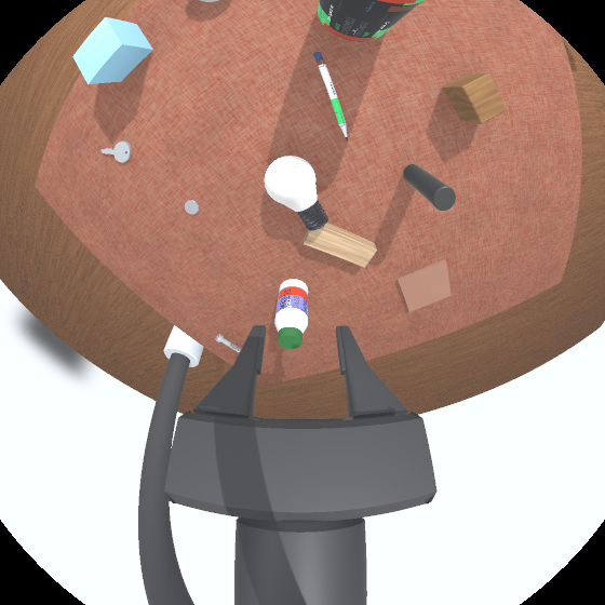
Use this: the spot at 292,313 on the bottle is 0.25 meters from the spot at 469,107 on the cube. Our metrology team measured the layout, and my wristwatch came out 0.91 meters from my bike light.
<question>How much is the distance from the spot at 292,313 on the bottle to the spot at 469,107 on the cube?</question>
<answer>0.25 meters</answer>
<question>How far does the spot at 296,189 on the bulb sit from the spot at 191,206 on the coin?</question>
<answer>approximately 0.12 meters</answer>
